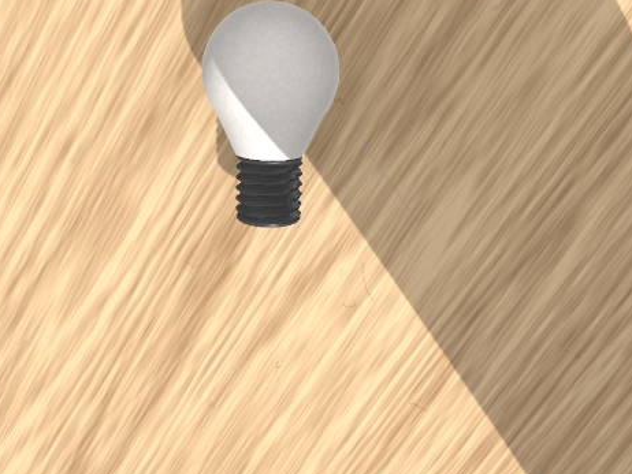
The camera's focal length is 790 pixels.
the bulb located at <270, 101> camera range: 5.7 inches
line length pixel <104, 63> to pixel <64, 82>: 0.4 inches
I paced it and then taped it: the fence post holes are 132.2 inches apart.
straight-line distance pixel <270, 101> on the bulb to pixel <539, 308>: 3.3 inches
